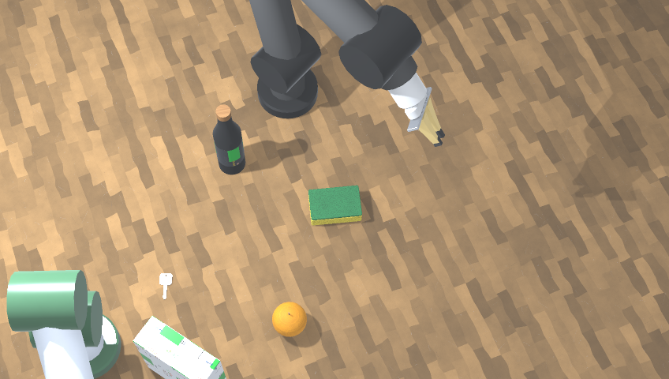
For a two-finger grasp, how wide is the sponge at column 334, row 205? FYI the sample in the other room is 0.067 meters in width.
0.11 meters
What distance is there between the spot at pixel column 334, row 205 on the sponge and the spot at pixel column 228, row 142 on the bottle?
0.27 meters
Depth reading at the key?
2.06 meters
